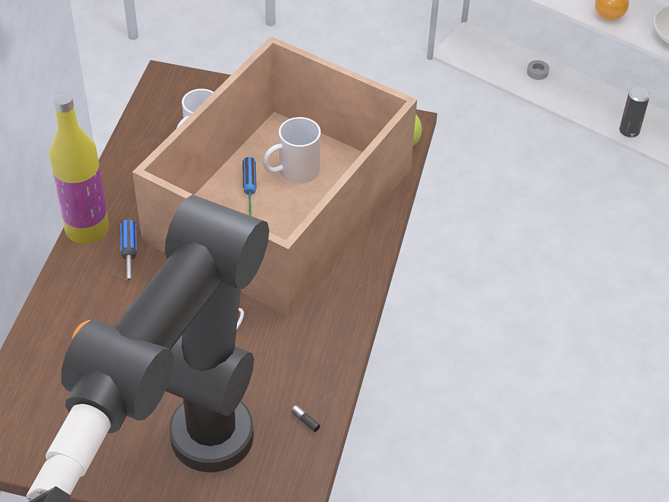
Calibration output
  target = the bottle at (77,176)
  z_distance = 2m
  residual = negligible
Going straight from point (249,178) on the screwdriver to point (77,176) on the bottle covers 0.32m.
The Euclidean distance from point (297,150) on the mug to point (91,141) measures 0.35m.
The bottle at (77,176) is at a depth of 2m.
